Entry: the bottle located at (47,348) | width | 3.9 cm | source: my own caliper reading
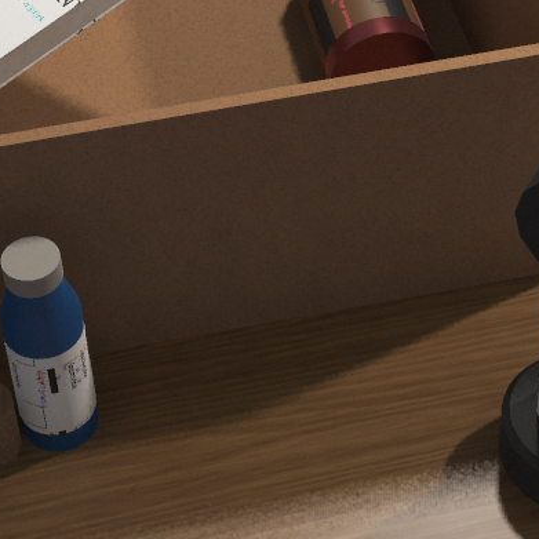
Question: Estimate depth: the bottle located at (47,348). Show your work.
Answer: Real size = 3.9 cm (from the question)
Opposite edges: (7, 350), (85, 337)
Size in the image = sqrt((85 - 7)^2 + (350 - 337)^2) = 79 px
Focal length ≈ 1880 px
Distance = focal length * real size / size in the image = 1880 * 3.9 / 79 = 92.8 cm
